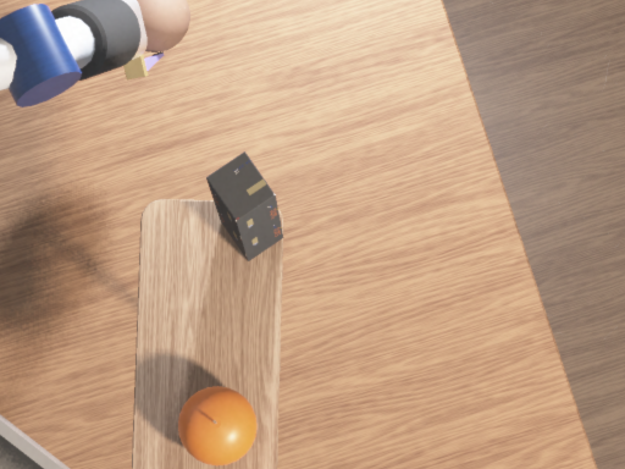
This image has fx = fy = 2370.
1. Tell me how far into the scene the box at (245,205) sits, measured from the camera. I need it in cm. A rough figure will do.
189 cm.
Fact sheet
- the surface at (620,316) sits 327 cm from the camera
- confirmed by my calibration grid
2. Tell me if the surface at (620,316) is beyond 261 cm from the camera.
Yes.
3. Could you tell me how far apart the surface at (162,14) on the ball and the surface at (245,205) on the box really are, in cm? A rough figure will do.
38 cm.
